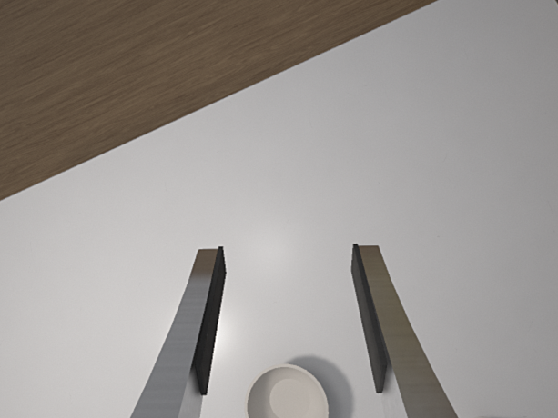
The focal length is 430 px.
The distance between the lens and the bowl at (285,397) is 17.8 in.
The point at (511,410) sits 16.5 in from the camera.
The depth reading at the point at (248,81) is 47.1 in.
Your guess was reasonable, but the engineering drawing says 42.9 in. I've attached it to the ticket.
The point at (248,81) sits 42.9 in from the camera.
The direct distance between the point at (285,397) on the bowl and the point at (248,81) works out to 33.4 in.
